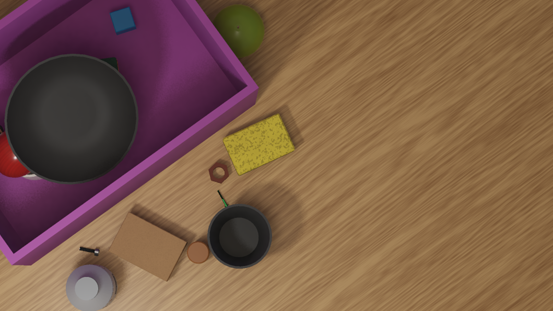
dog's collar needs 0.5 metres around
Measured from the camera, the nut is 2.3 metres away.
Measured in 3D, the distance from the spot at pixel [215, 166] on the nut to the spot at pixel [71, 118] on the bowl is 0.2 metres.
